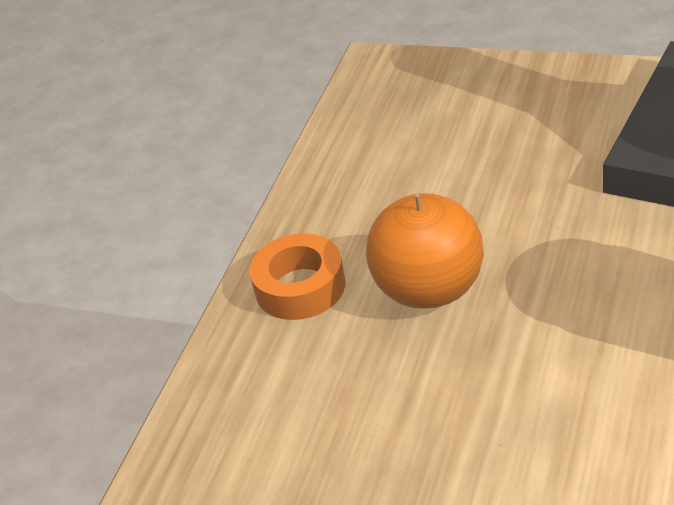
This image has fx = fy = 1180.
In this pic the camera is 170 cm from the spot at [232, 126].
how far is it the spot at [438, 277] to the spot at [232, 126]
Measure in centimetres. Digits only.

126

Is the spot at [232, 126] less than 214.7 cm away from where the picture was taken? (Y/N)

Y.

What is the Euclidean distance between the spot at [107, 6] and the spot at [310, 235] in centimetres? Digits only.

160.2

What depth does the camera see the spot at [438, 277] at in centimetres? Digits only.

46.9

